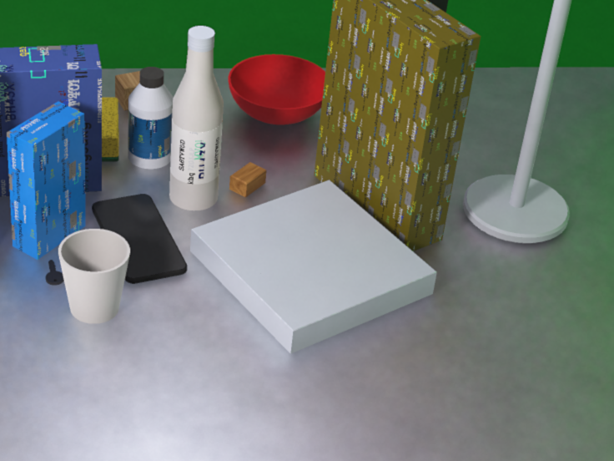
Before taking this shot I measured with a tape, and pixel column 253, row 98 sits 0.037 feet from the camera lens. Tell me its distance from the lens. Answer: That 0.037 feet doesn't fit this picture. I'd estimate 6.2 feet.
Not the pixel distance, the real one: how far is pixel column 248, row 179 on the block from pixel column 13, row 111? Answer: 1 foot
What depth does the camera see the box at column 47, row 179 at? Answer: 5 feet
